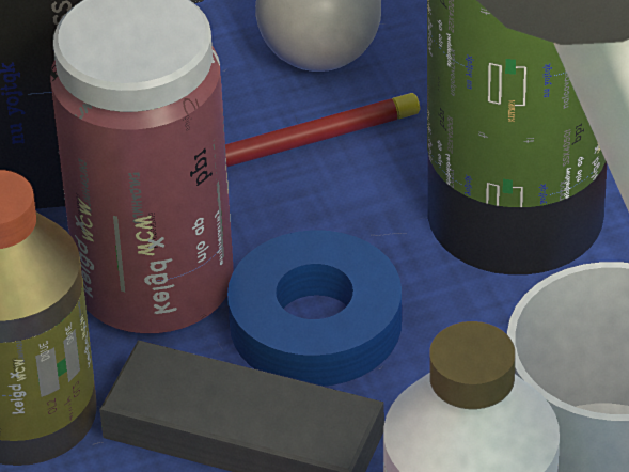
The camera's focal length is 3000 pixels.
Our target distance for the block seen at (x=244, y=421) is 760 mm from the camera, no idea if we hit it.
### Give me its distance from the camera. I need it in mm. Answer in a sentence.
The camera depth at the block seen at (x=244, y=421) is 1186 mm.

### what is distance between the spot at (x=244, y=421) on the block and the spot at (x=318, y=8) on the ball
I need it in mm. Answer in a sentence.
The segment joining the spot at (x=244, y=421) on the block and the spot at (x=318, y=8) on the ball has a length of 222 mm.

